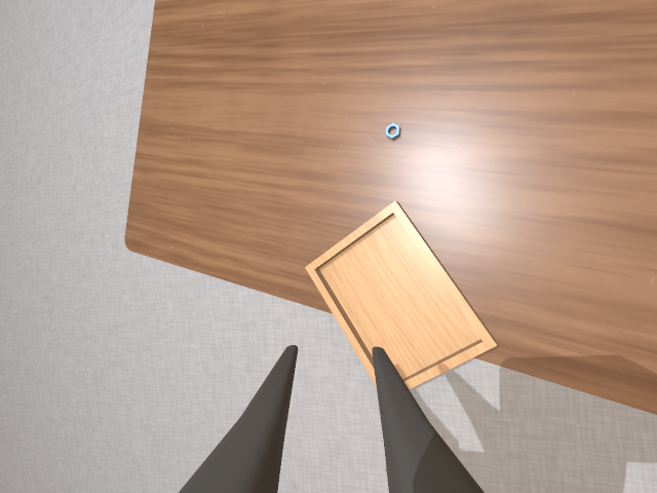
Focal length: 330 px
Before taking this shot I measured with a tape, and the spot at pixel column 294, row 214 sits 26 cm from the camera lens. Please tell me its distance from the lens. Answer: 26 cm
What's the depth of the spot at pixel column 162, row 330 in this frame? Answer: 32 cm
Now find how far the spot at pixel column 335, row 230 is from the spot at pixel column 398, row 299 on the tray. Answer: 6.7 cm
